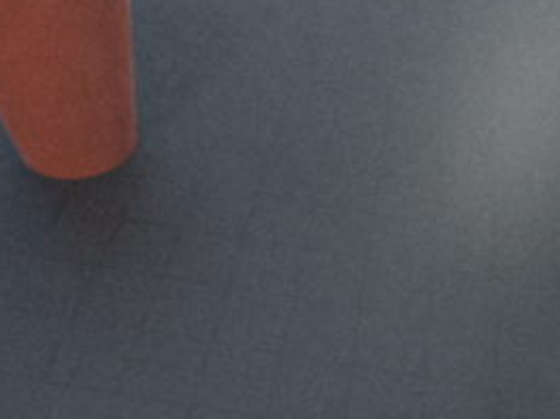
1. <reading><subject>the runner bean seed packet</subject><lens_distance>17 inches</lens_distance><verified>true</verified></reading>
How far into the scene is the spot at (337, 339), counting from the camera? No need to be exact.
9 inches
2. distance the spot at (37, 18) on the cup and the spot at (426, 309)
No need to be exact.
7 inches
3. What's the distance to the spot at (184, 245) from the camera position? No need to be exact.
10 inches
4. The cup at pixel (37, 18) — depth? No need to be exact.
9 inches
